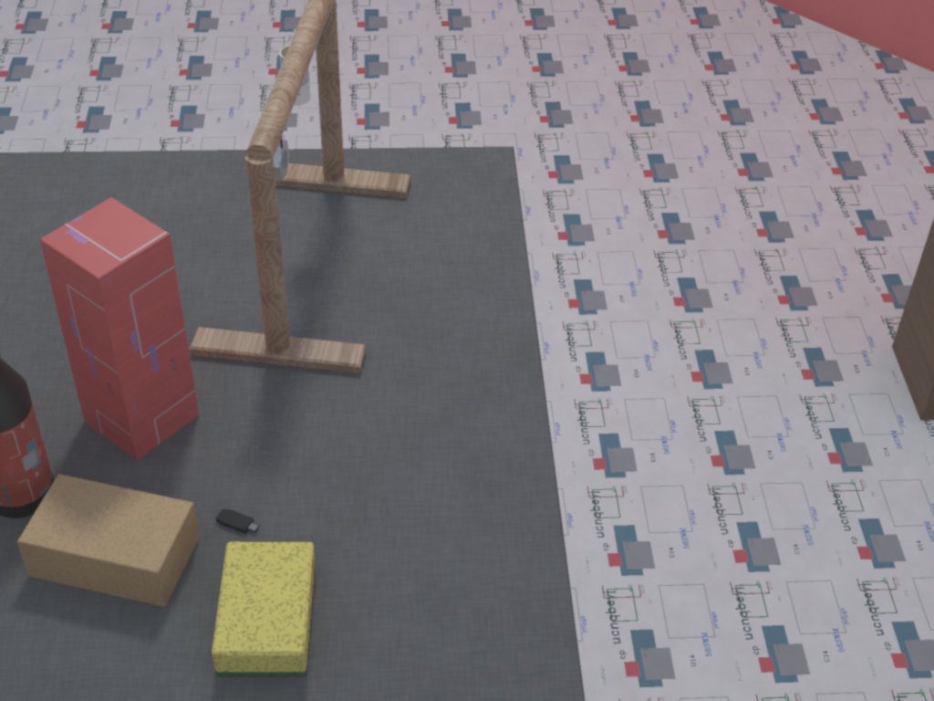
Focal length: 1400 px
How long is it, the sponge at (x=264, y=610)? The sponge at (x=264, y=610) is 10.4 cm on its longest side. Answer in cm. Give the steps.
True size = 10.4 cm (your figure)
So the length is 10.4 cm.
